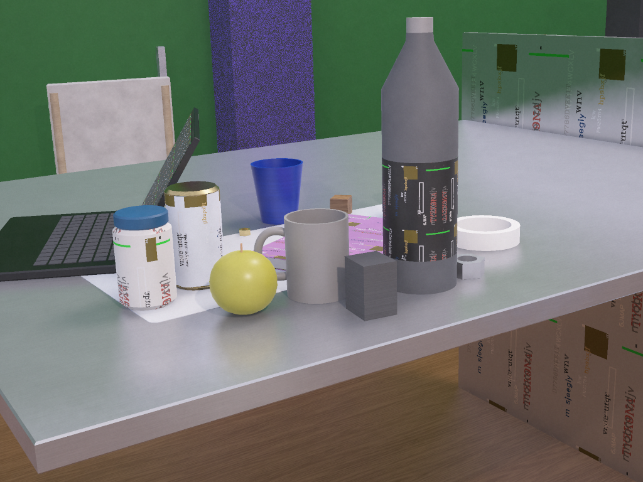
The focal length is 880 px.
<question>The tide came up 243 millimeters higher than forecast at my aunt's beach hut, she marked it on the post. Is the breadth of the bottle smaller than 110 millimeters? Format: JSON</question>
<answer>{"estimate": true}</answer>
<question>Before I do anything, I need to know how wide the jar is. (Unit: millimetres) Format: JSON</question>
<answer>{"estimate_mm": 64}</answer>
